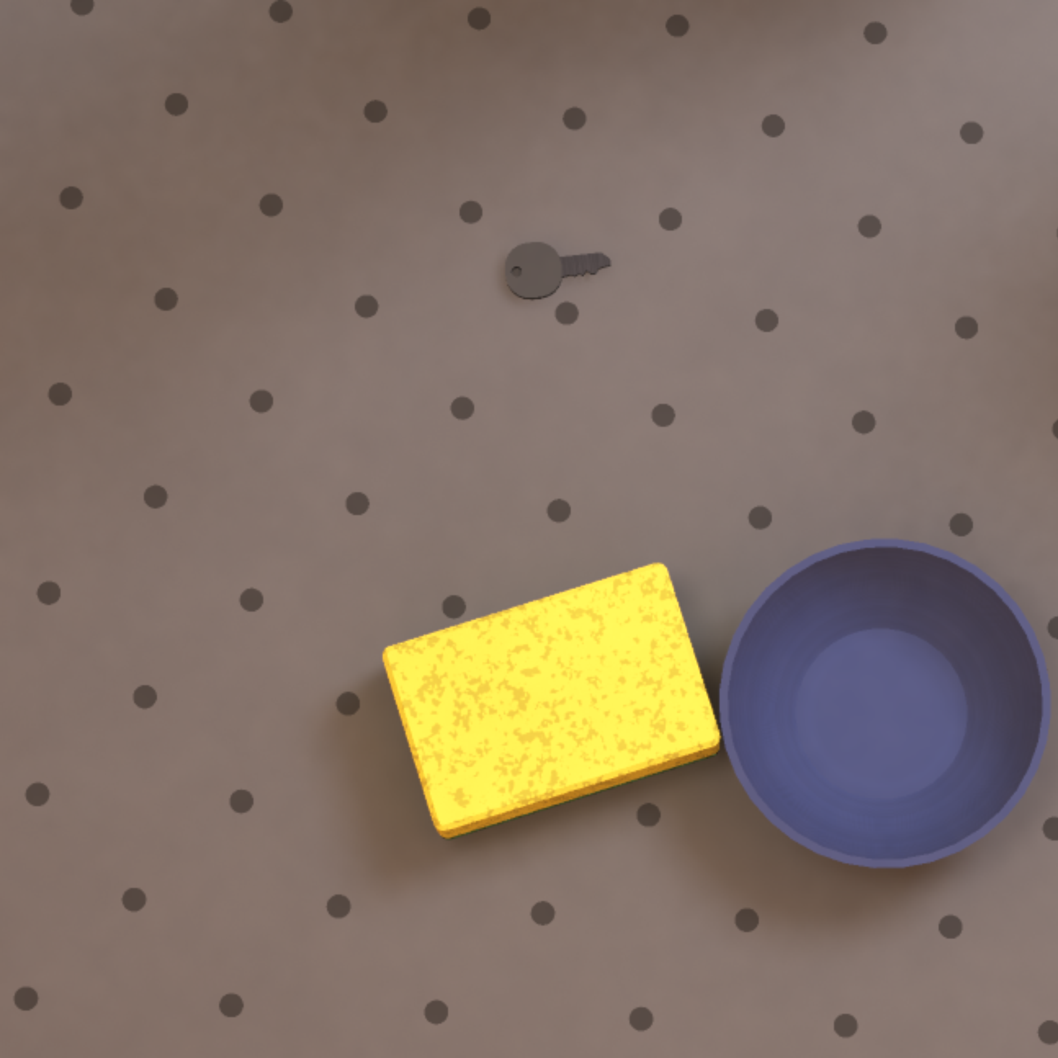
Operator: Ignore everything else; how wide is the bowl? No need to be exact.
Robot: About 0.1 metres.
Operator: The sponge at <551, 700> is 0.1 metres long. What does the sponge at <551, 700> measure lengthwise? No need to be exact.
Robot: 0.1 metres.
